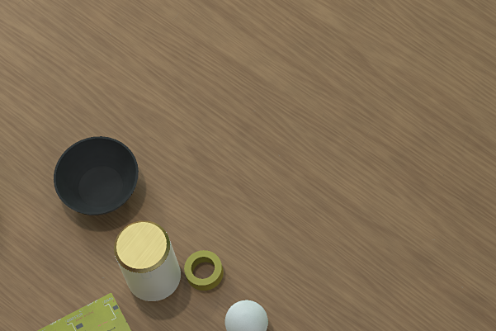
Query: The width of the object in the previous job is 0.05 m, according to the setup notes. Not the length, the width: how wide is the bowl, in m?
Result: about 0.12 m
